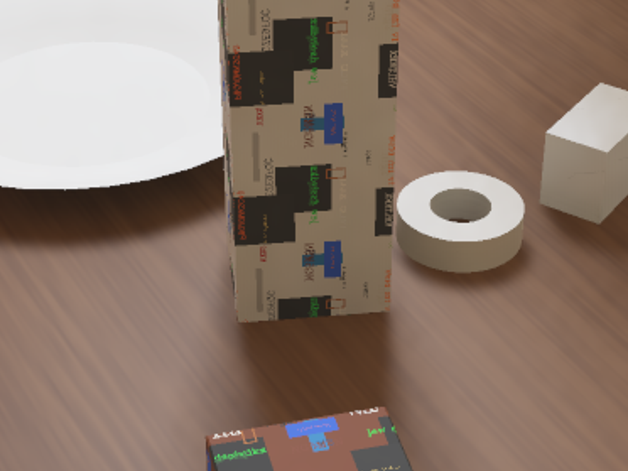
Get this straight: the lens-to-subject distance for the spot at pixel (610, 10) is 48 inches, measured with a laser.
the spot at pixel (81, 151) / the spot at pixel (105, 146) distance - 0.6 inches
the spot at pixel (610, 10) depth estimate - 48 inches
